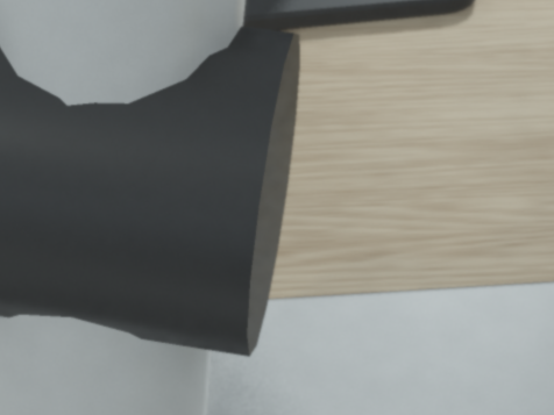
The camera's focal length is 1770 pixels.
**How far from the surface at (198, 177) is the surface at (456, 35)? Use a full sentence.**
The segment joining the surface at (456, 35) and the surface at (198, 177) has a length of 482 millimeters.

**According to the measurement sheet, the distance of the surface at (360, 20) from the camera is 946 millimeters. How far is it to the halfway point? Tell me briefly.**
That comes to 473 millimeters.

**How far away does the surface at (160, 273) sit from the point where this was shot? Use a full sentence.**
The distance from the camera to the surface at (160, 273) is 448 millimeters.

